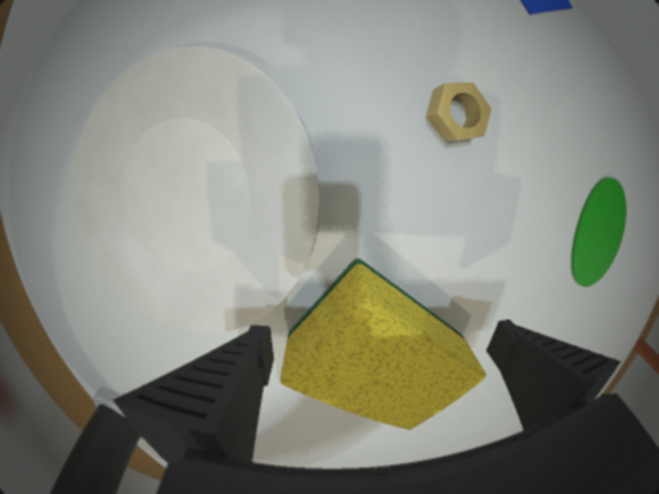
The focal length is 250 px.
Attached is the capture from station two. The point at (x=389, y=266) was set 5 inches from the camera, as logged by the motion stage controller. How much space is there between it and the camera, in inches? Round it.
5 inches
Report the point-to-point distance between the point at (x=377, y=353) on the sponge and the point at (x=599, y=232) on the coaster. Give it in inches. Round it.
around 8 inches
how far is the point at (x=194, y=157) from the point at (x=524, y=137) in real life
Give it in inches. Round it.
around 7 inches
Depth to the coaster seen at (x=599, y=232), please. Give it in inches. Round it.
around 5 inches
